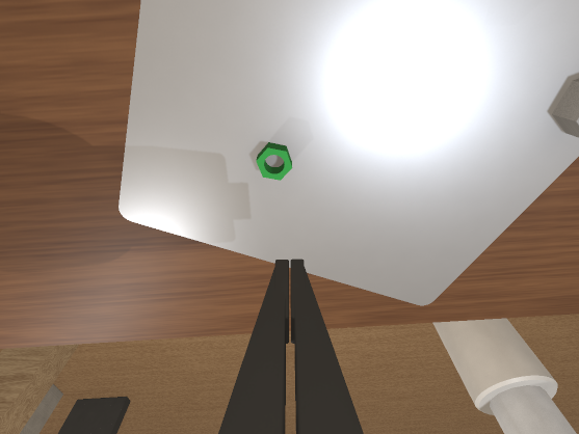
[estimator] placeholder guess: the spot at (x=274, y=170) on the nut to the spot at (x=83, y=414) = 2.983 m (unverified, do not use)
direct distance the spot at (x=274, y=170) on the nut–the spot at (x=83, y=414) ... 2.648 m
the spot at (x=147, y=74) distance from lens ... 0.149 m
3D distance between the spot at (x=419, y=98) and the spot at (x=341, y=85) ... 0.046 m
